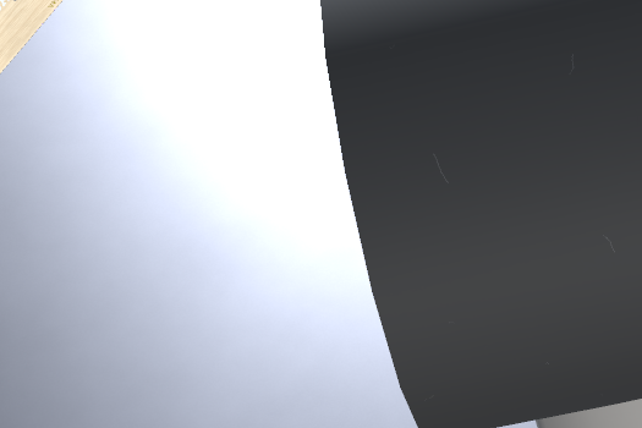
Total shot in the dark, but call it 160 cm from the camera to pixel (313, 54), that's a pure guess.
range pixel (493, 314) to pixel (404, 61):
5 cm
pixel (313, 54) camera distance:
146.5 cm
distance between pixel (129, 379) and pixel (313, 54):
18.8 cm
